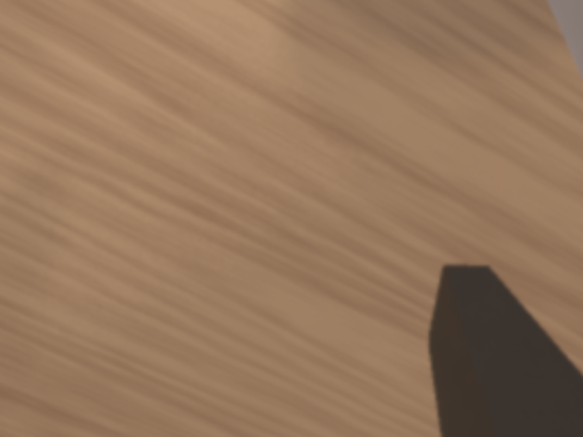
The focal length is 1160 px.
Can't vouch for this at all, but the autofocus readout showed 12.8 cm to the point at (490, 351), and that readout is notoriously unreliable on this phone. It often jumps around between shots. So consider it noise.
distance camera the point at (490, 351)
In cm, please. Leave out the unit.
13.6
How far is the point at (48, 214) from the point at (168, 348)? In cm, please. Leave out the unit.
6.1
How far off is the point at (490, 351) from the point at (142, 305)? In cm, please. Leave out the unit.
20
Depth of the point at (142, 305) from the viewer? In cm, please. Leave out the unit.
32.5
